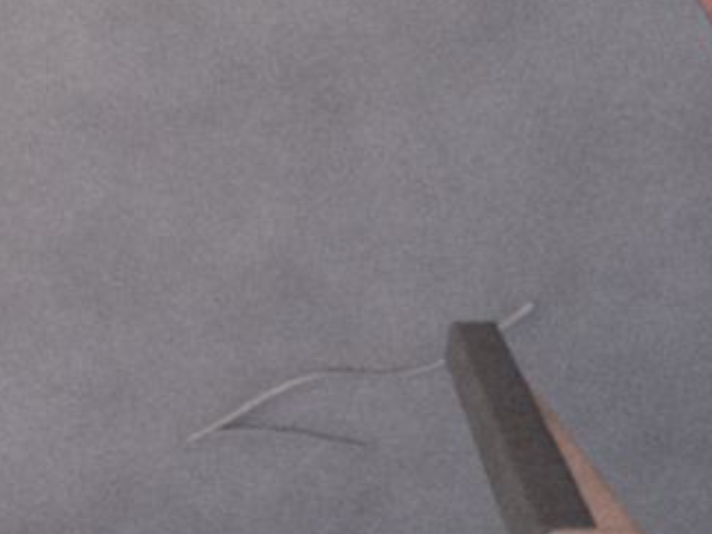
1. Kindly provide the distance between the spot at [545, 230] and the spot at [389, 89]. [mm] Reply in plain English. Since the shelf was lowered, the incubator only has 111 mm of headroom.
Straight-line distance, the spot at [545, 230] to the spot at [389, 89]: 84 mm.
